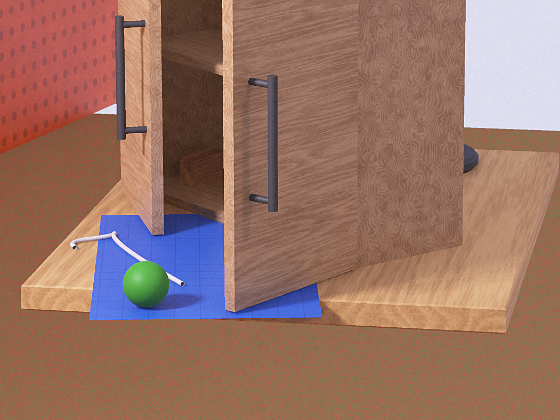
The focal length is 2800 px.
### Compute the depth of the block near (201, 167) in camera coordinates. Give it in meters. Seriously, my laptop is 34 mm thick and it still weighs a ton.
3.5

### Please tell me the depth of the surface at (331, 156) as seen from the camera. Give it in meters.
3.1

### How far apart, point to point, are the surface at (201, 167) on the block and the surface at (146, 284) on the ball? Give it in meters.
0.51

